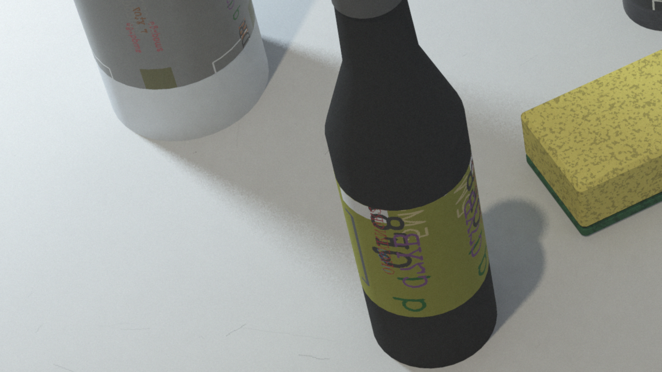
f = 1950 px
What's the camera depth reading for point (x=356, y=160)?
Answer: Looks like 0.81 m.
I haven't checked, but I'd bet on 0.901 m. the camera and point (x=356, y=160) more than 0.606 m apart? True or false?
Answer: true
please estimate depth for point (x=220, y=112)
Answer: Around 1.023 m.
